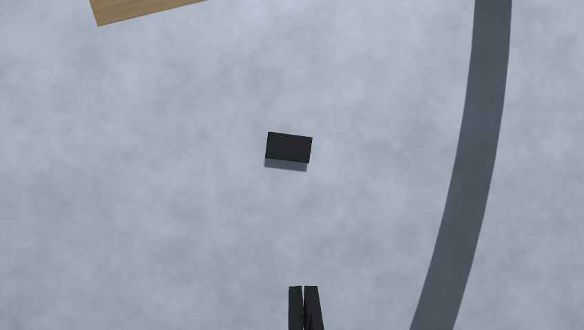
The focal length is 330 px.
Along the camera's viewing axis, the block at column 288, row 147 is 364mm out.
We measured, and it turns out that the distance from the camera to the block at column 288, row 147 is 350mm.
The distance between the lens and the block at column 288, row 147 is 350mm.
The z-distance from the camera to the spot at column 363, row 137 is 373mm.
